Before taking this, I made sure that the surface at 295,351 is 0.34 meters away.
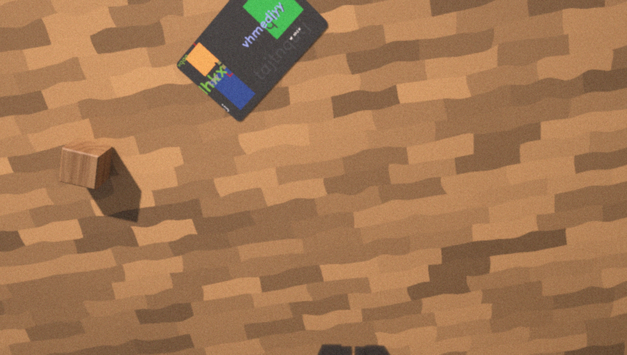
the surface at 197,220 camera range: 0.308 meters
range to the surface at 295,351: 0.34 meters
